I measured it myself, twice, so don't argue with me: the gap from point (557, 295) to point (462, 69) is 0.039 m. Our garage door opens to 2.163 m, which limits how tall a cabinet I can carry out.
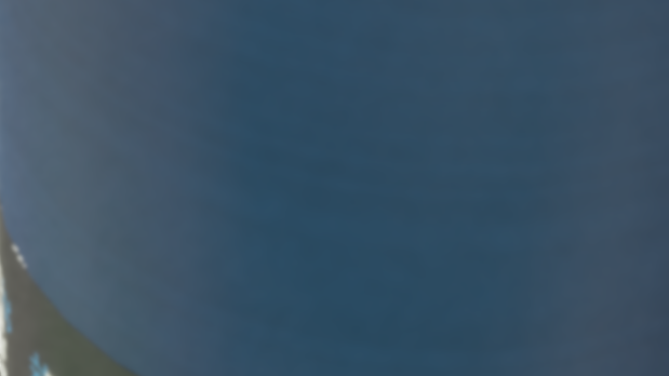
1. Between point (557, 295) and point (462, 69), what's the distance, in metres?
I get 0.039 m.
